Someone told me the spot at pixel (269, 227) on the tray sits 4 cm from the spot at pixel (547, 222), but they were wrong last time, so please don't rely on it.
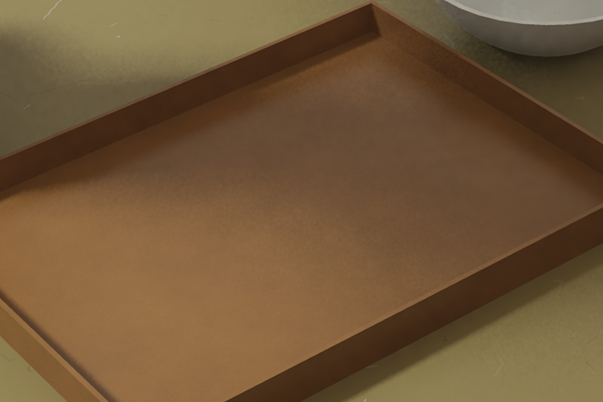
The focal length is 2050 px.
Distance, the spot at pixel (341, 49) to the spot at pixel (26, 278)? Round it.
I'd say 22 cm.
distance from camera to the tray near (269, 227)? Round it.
89 cm, roughly.
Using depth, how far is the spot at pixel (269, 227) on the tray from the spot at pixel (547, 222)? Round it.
Estimated: 12 cm.
